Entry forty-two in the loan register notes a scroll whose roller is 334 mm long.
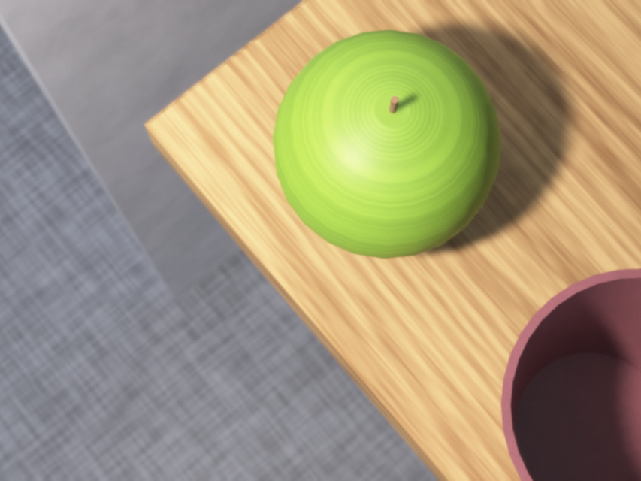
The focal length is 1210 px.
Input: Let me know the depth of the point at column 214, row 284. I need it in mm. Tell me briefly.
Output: About 1296 mm from the camera.
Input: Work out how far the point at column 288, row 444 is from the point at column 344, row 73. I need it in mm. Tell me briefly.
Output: About 892 mm, straight-line.
